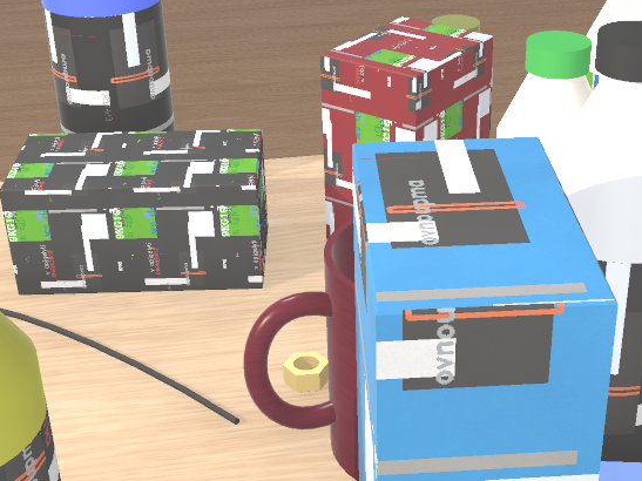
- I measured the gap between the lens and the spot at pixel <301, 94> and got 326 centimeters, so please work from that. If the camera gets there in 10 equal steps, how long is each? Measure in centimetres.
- 32.6 centimeters
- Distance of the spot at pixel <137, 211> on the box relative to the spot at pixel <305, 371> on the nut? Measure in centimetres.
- 13.5 centimeters
